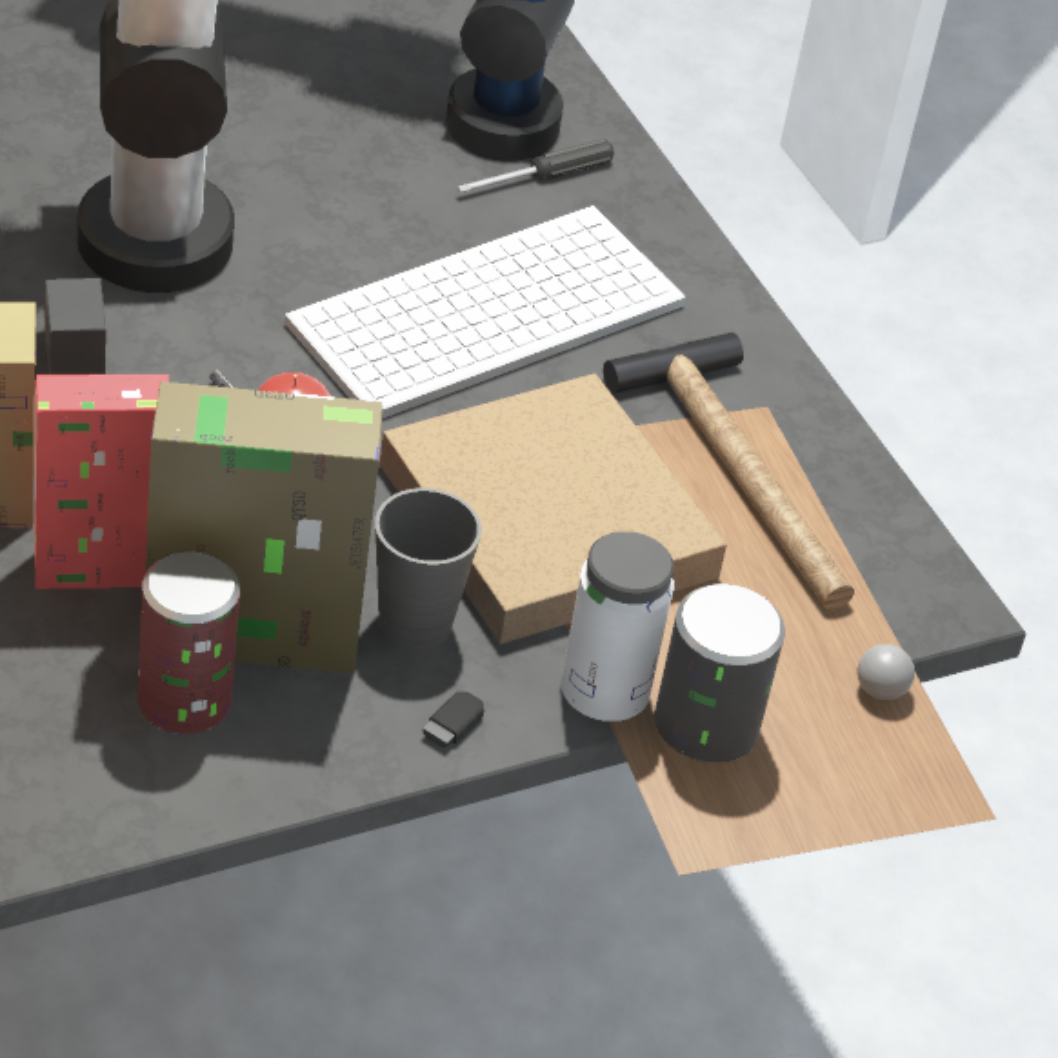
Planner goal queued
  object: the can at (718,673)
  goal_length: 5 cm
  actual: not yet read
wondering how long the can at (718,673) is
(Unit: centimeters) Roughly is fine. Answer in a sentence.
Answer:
It measures roughly 12 cm.
